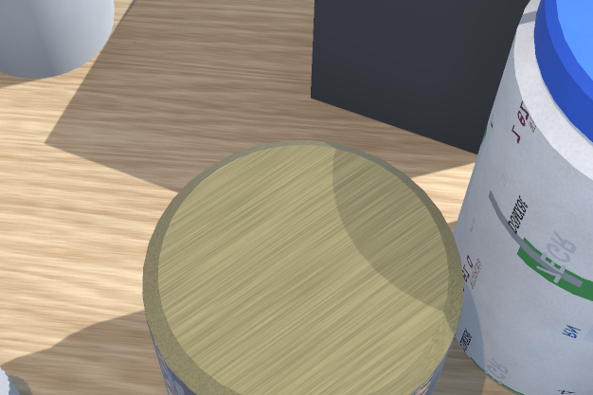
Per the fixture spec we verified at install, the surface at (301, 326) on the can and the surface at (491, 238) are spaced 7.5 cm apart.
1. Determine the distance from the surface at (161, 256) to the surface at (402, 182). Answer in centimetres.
6 cm
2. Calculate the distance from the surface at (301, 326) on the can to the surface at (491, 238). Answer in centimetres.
7.5 cm
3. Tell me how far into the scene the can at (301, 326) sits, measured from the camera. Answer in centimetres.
22.9 cm
